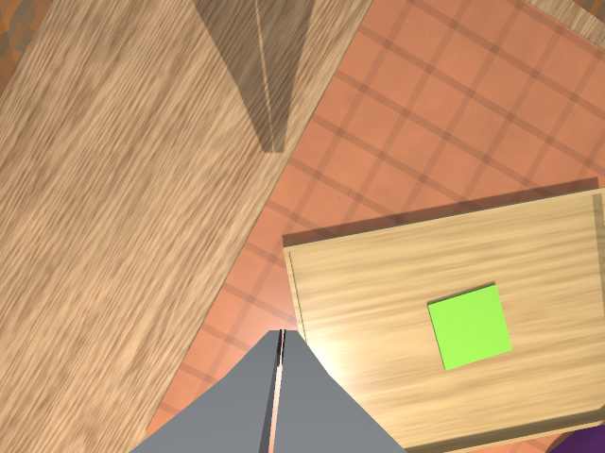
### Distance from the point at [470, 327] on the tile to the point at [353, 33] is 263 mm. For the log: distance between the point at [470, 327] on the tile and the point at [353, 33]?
263 mm.

